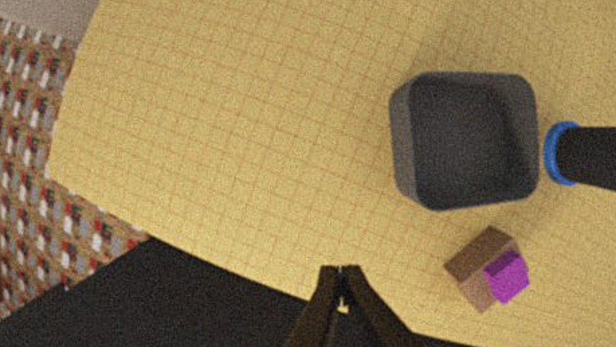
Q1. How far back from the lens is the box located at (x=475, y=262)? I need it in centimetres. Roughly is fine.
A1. 30 cm.

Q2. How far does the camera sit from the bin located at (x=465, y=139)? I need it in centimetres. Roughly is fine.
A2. 33 cm.

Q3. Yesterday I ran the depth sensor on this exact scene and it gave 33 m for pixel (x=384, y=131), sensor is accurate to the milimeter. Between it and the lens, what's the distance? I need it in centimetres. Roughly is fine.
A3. 33 m can't be right. It looks like about 33 cm.

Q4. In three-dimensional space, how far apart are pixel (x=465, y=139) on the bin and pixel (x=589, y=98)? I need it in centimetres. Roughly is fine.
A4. 25 cm.

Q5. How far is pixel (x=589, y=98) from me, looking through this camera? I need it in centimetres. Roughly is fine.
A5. 32 cm.

